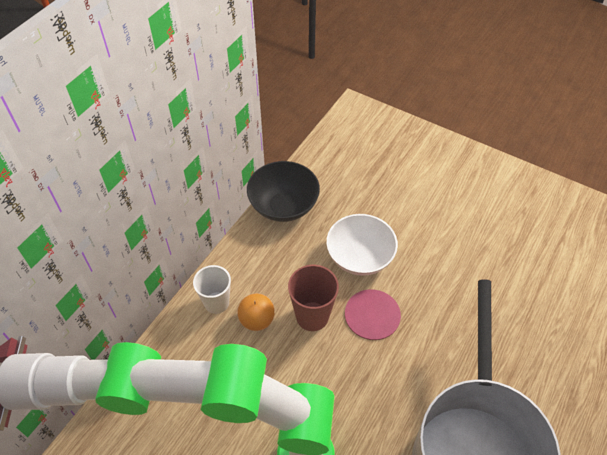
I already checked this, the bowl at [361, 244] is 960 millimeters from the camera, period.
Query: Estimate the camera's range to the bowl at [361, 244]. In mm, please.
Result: 960 millimeters
